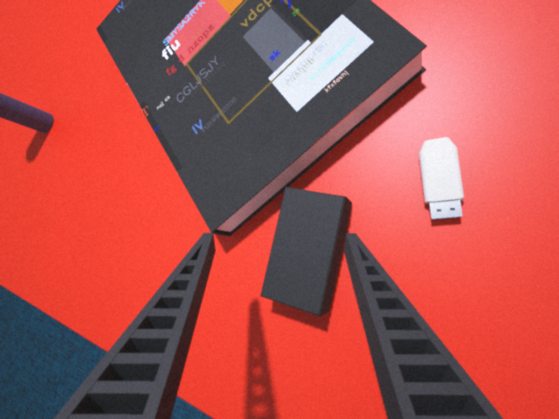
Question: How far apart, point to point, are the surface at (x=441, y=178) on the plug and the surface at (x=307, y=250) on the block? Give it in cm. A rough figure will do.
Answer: 8

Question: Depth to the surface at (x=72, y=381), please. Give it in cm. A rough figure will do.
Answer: 123

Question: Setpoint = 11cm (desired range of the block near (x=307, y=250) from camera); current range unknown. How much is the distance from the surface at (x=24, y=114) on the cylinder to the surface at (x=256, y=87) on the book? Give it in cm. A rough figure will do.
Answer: 25

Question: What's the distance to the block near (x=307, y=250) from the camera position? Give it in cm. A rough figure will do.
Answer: 17

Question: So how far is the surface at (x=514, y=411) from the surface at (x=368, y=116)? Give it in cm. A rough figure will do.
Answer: 16

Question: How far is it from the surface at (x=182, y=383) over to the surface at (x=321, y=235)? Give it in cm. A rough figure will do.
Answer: 14

